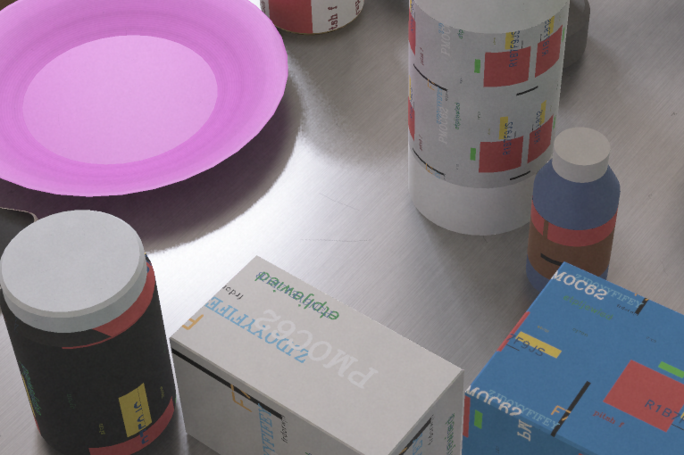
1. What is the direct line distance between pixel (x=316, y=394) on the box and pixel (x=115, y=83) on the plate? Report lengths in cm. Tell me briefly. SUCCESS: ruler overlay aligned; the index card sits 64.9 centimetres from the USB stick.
The distance from pixel (x=316, y=394) on the box to pixel (x=115, y=83) on the plate is 36 centimetres.
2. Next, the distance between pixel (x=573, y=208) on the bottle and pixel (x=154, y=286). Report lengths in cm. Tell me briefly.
Taking depth into account, pixel (x=573, y=208) on the bottle and pixel (x=154, y=286) are 23.2 centimetres apart.
